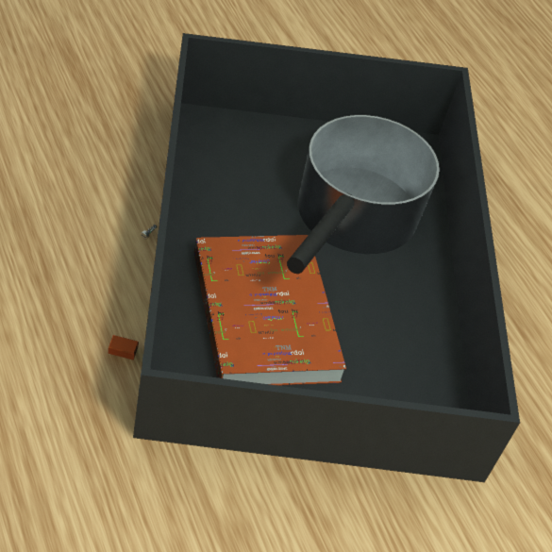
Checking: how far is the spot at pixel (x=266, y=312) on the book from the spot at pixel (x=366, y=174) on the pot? ~0.33 m.
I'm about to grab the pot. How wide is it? ~0.16 m.
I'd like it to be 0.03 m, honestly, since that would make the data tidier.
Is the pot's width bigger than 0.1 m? Yes.
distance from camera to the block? ~1.34 m.
